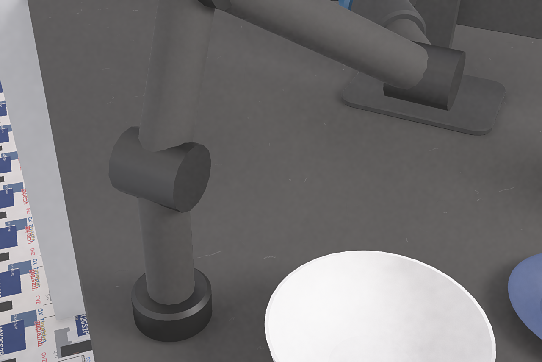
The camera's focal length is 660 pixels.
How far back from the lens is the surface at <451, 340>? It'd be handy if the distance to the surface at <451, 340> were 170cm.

57.1cm

